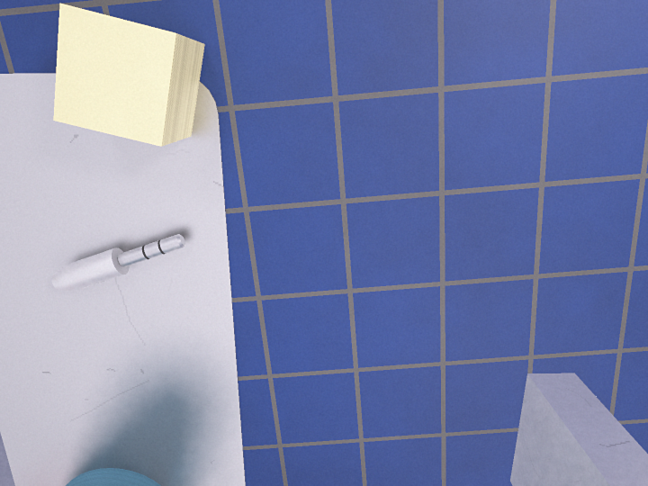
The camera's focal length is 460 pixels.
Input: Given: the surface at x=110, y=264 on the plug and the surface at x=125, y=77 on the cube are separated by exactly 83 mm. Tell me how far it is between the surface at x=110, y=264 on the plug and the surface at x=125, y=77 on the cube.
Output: 83 mm
